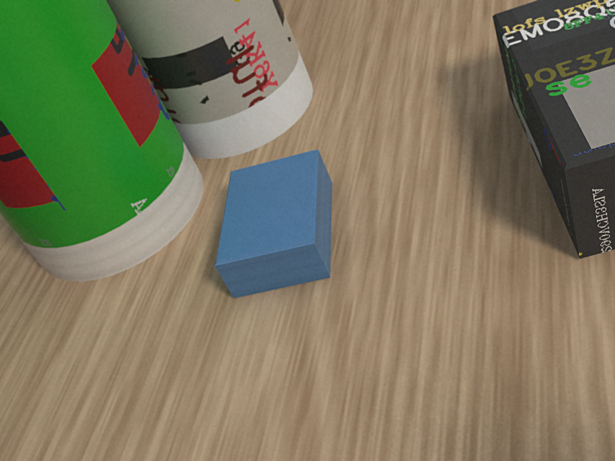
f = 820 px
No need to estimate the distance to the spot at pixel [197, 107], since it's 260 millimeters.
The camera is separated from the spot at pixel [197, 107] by 260 millimeters.
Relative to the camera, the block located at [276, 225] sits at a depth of 215 millimeters.
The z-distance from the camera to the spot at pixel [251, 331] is 211 millimeters.
